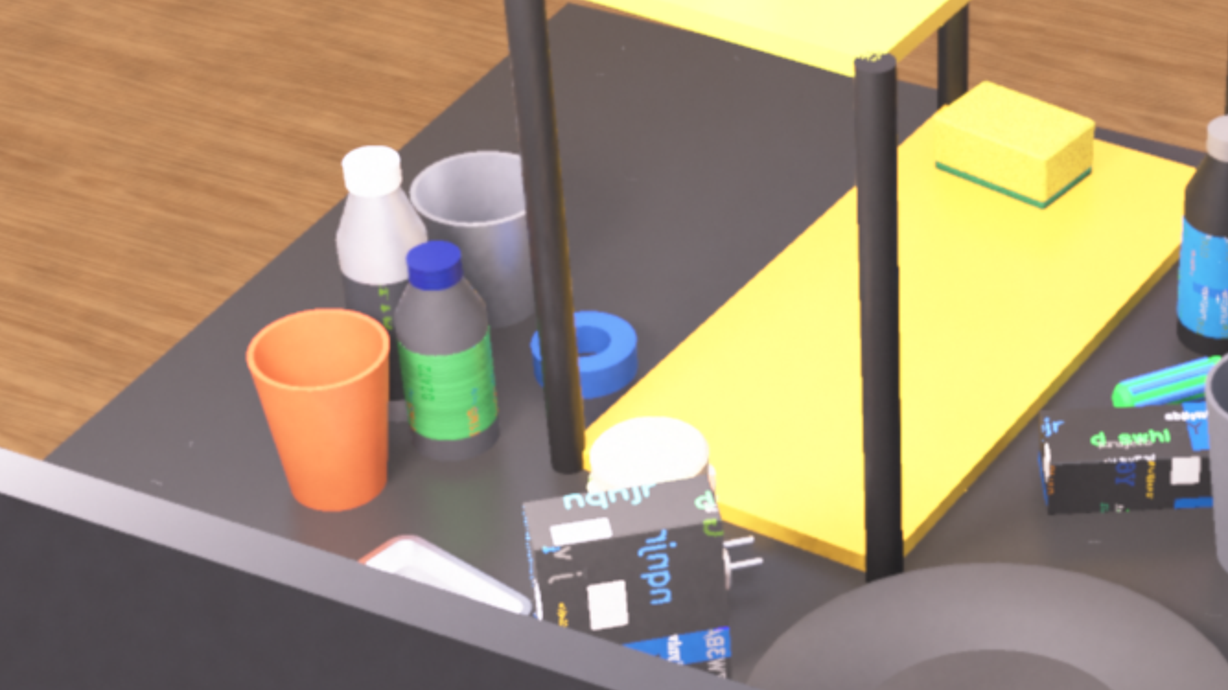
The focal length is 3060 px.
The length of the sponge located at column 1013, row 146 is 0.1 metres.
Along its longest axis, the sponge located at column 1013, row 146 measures 0.1 metres.
